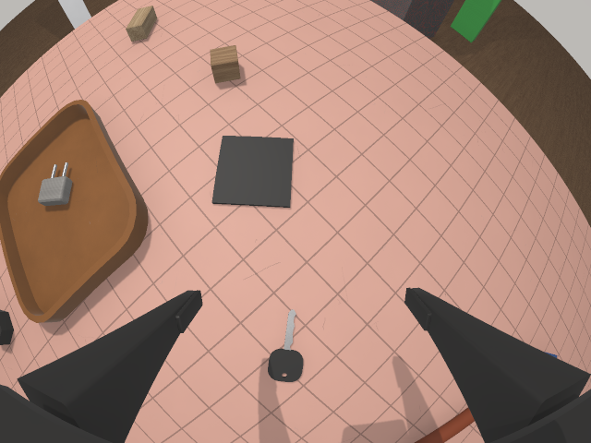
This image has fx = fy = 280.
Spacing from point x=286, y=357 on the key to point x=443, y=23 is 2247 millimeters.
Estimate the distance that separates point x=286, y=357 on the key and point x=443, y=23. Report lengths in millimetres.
2247 millimeters
